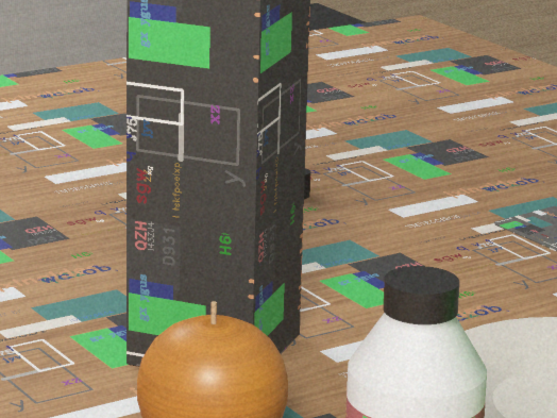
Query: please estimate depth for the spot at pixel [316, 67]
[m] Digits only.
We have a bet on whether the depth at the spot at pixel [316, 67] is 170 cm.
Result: 1.544
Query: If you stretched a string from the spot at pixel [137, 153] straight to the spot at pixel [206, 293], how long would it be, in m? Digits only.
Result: 0.076
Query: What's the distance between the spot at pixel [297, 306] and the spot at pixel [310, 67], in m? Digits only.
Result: 0.512
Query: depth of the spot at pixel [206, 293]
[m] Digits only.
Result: 0.998
